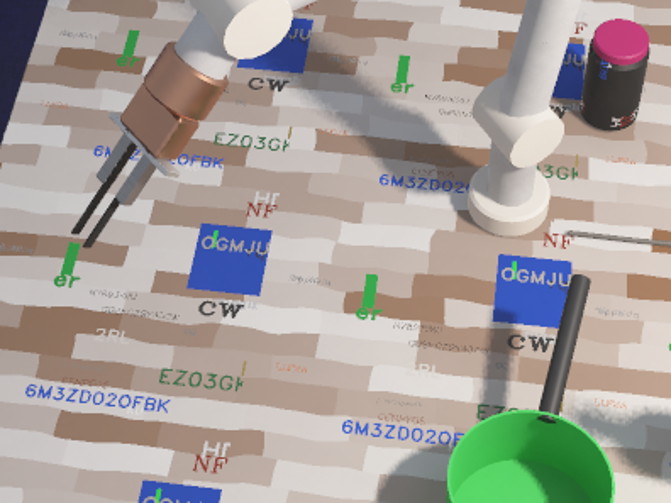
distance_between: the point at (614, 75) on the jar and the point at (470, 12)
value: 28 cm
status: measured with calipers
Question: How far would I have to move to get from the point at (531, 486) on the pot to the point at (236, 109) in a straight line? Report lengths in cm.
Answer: around 63 cm

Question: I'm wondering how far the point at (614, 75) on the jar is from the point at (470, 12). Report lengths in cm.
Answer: 28 cm

